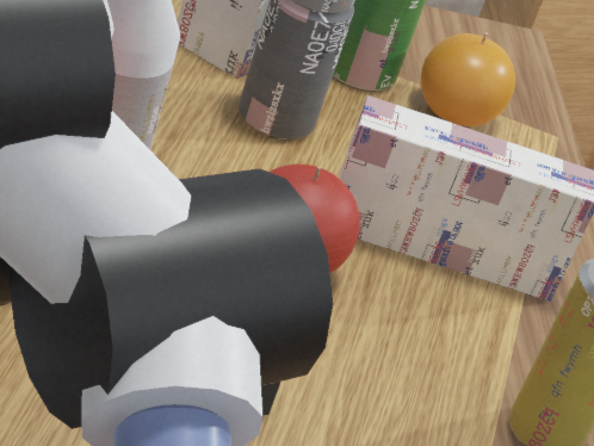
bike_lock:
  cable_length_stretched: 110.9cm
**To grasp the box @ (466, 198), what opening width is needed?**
10cm

